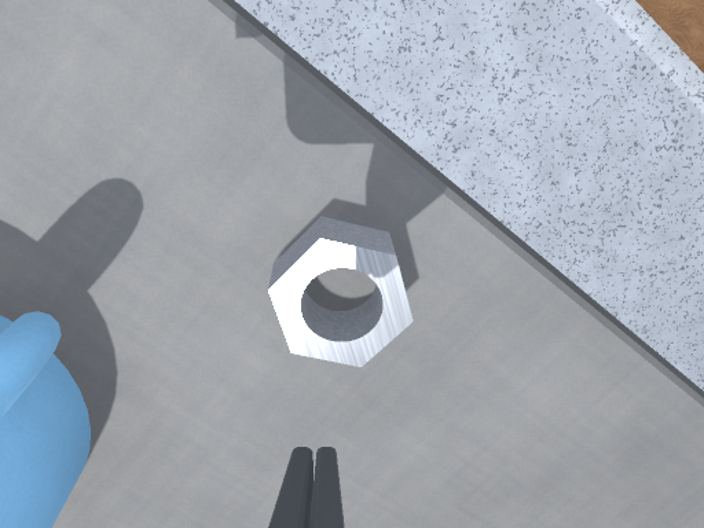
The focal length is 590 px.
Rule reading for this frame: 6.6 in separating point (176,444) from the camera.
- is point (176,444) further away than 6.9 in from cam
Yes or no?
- No
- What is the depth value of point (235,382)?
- About 6.3 in
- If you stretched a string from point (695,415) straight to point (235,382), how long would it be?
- About 5.3 in
